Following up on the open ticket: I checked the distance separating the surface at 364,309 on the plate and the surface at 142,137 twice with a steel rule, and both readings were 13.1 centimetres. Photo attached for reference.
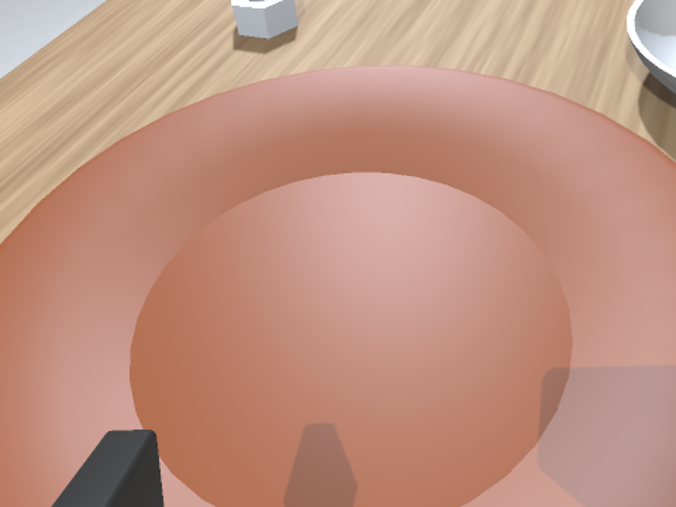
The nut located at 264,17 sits 36.5 centimetres from the camera.
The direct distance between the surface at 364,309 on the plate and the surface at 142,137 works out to 13.1 centimetres.
